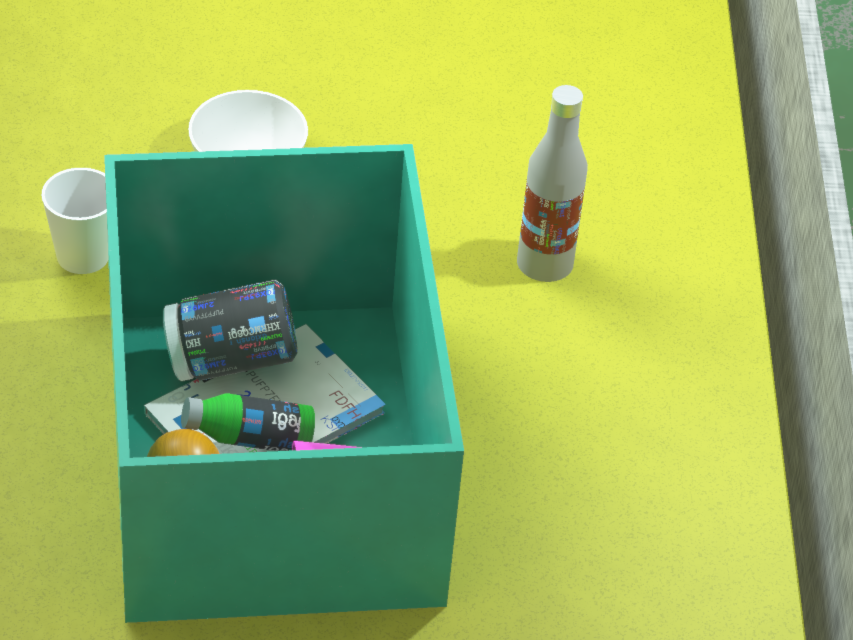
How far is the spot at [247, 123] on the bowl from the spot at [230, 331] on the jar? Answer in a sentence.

It's about 0.4 m.

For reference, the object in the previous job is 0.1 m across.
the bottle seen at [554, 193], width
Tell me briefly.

About 0.06 m.

